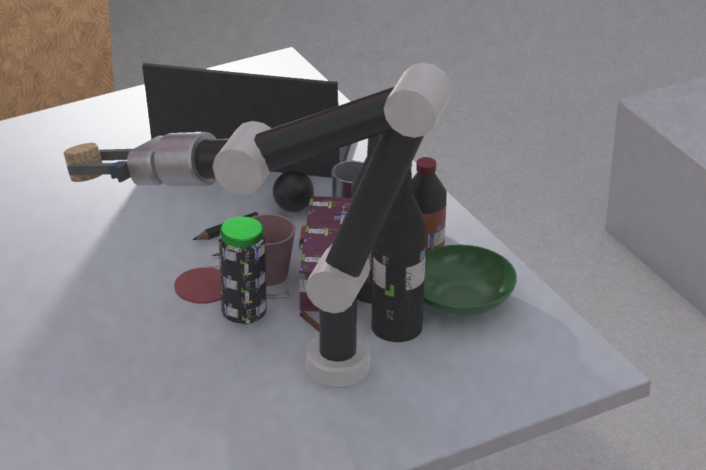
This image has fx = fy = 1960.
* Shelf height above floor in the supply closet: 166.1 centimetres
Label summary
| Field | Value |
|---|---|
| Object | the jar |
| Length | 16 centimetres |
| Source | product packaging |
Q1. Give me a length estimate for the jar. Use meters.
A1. 0.16

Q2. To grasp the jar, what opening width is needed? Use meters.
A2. 0.07

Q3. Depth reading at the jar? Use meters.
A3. 2.8

